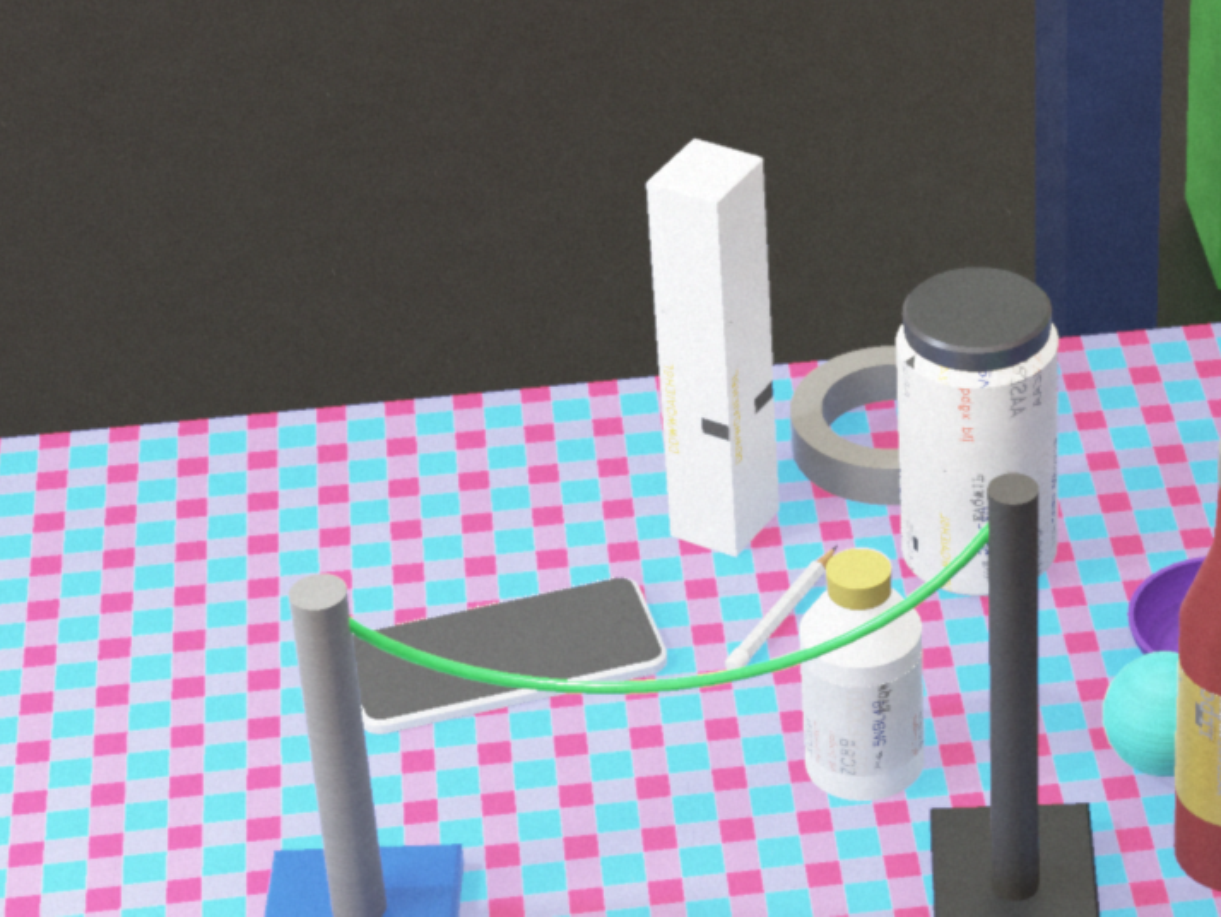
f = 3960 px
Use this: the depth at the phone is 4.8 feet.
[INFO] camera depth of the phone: 4.8 feet.
